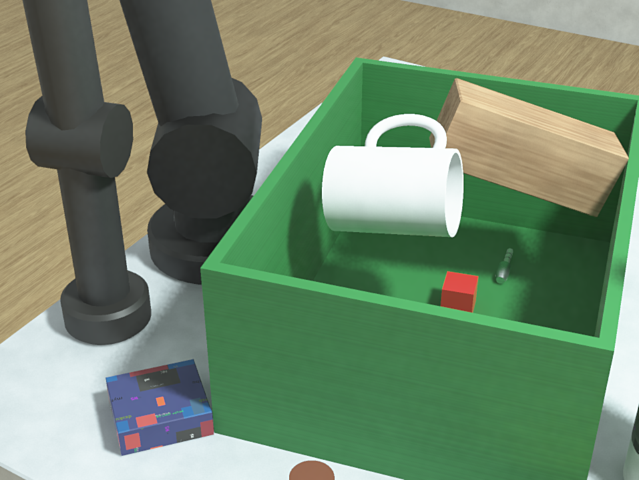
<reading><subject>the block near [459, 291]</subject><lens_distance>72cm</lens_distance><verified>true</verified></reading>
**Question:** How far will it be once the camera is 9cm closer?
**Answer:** 63cm.

